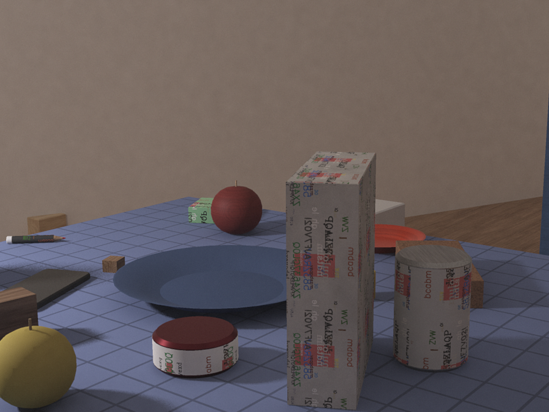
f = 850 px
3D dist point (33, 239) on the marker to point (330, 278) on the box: 72.1 centimetres.
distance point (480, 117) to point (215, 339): 399.1 centimetres.
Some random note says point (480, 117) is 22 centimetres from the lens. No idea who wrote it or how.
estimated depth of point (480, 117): 458.2 centimetres.
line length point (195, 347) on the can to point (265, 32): 317.9 centimetres.
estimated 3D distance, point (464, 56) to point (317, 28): 92.6 centimetres.
